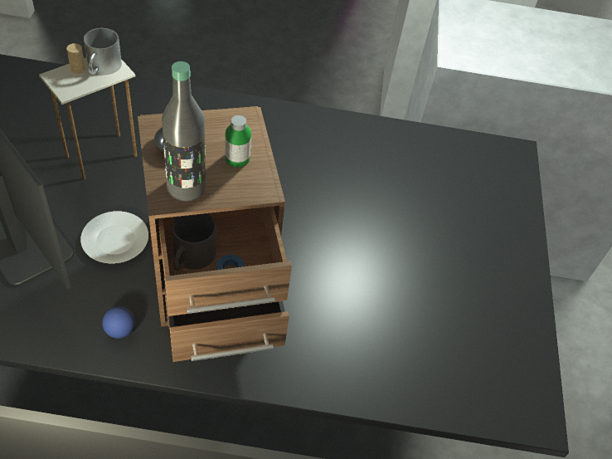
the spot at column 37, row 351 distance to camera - 1.6 m
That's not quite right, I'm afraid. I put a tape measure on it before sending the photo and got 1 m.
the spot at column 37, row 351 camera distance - 1 m
